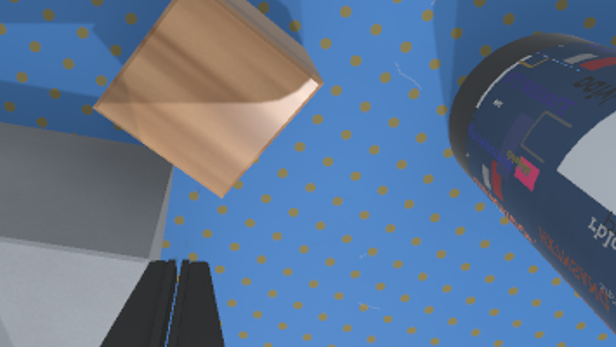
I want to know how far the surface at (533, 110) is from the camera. 145 mm
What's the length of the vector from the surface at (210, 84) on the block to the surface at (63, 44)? 64 mm
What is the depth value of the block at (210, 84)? 127 mm
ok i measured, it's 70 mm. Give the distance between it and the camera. 70 mm
